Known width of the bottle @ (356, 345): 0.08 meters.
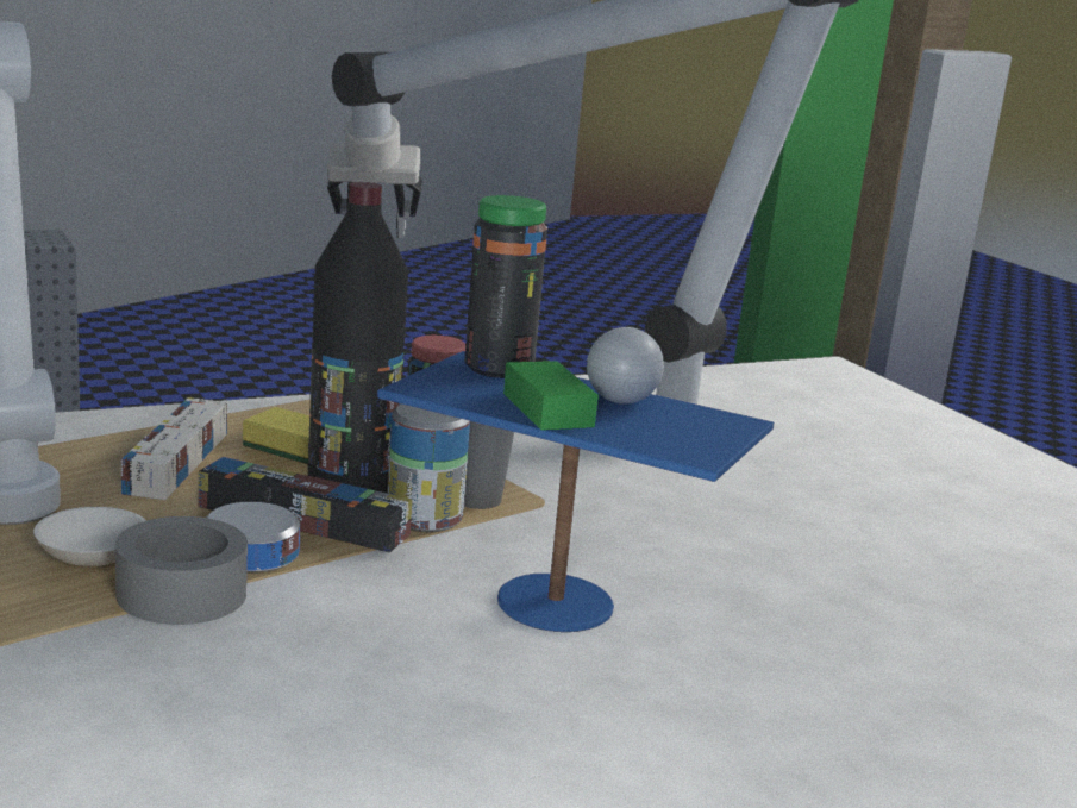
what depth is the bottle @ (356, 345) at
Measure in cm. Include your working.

Real size = 8.0 cm (your figure)
Edge pixels: (313, 335), (403, 338)
Apparent size = √((403 − 313)² + (338 − 335)²) = 90 px
Focal length ≈ 1430 px
Distance = focal length × real size / apparent size = 1430 × 8.0 / 90 = 127.1 cm
